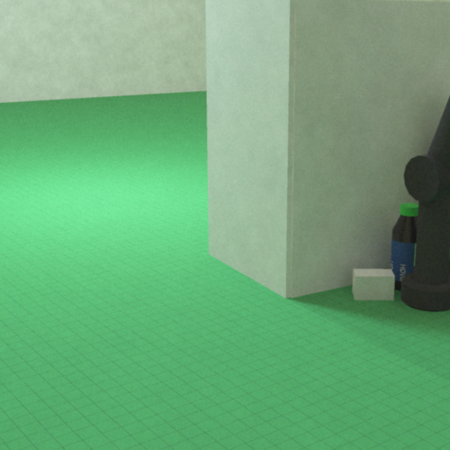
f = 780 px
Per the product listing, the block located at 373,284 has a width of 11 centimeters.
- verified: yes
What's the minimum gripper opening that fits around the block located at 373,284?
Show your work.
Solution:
Actual span = 11.0 cm (your figure)
So the width is 11.0 cm.
